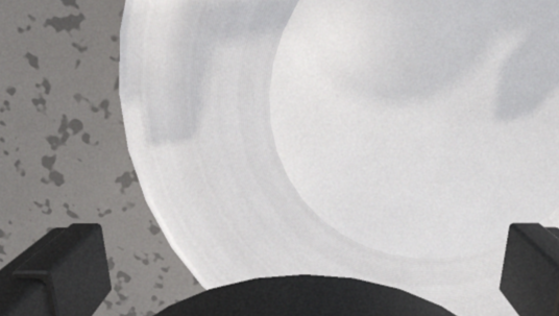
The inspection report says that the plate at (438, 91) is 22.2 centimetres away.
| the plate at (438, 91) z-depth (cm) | 22.2 |
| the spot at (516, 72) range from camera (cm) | 21.6 |
